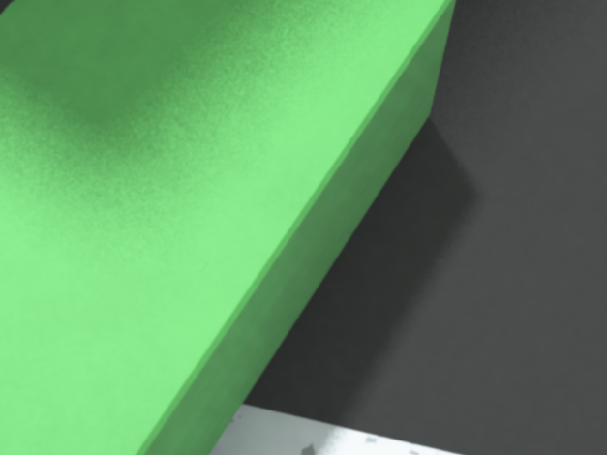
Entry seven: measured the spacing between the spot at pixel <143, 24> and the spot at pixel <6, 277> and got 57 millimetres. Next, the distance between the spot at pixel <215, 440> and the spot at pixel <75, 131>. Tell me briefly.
60 millimetres
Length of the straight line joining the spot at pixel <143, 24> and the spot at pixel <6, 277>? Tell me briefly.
That's given as 57 millimetres.
